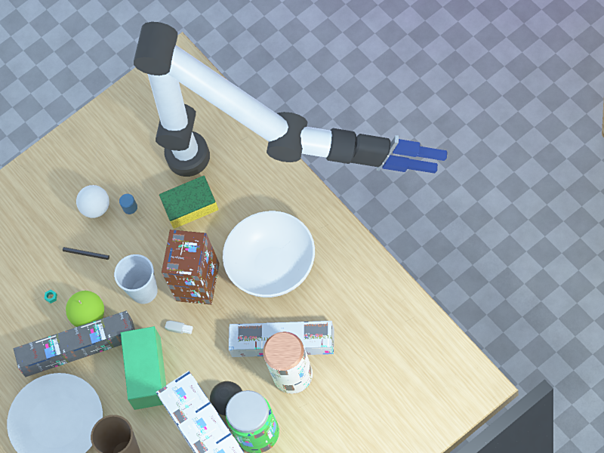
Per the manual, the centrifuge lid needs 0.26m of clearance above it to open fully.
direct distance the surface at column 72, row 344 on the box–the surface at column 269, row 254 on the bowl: 0.36m
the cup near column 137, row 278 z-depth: 3.04m
